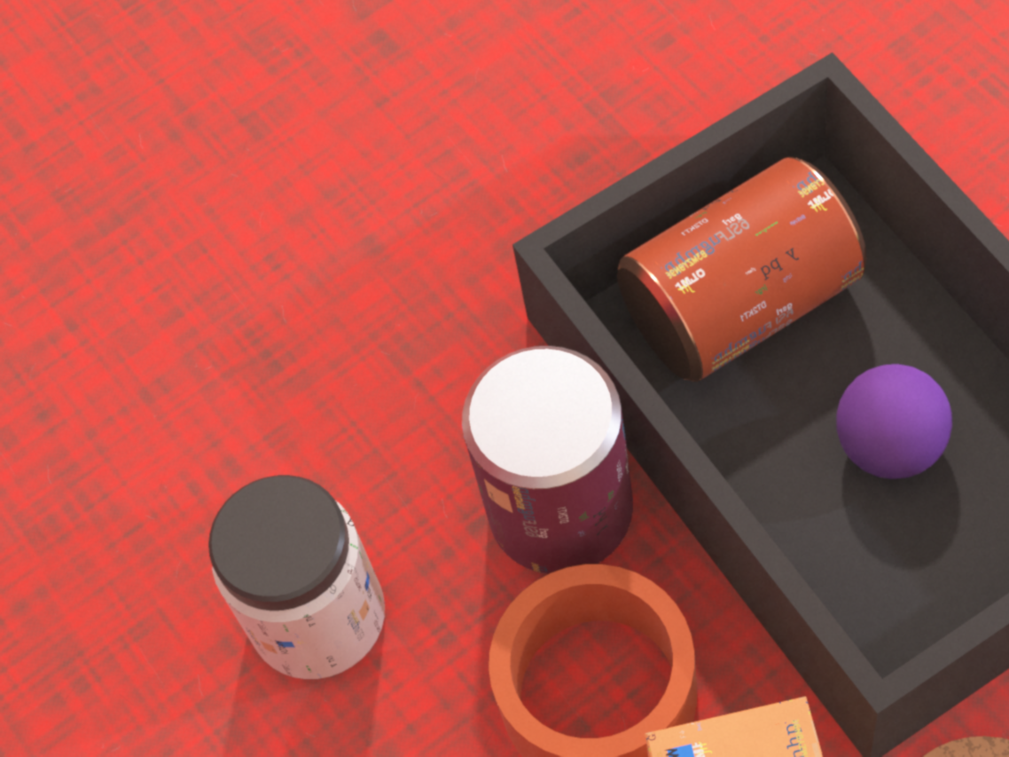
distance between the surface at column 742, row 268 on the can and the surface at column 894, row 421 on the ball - 10.7 cm.
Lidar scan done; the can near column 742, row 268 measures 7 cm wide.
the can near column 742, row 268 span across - 7 cm.
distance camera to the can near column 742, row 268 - 96.2 cm.
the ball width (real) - 5.3 cm.
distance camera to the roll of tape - 94 cm.
